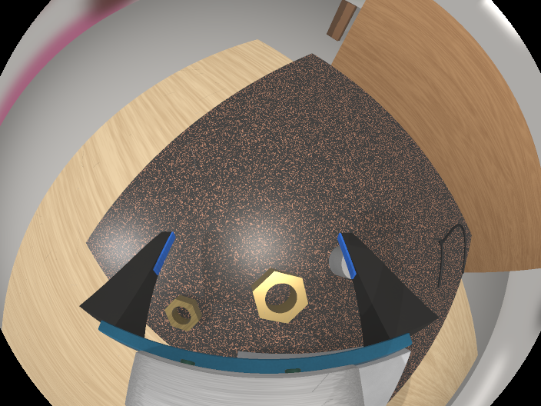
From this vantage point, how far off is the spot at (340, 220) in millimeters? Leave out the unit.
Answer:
168
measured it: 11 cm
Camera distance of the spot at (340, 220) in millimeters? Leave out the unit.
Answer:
110
